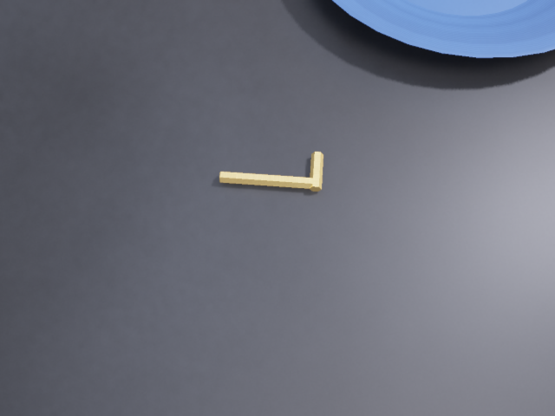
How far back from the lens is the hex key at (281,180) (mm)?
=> 262 mm
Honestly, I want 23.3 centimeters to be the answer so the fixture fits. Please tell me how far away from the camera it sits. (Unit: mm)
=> 262 mm
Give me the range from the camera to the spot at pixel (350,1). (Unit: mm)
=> 297 mm
